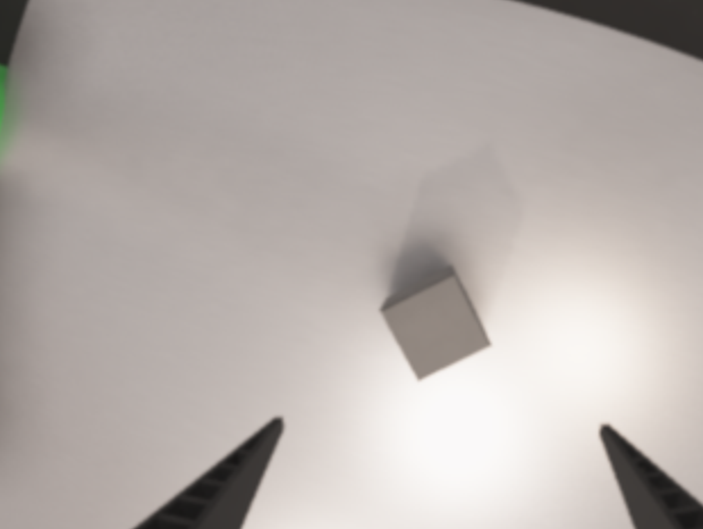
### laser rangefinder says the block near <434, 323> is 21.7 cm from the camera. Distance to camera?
21.7 cm

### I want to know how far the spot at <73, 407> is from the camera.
29.9 cm

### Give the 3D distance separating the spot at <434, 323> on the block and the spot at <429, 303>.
0.9 cm

